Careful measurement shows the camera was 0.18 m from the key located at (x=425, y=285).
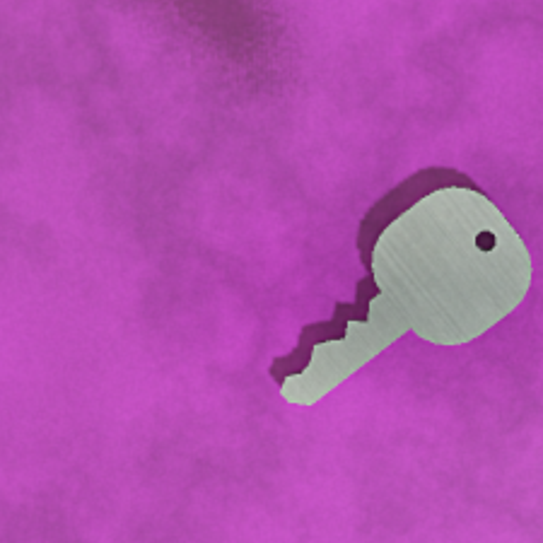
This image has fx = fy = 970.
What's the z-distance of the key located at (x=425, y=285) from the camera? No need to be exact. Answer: 0.18 m.
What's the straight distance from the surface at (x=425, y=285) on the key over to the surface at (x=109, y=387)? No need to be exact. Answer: 0.07 m.
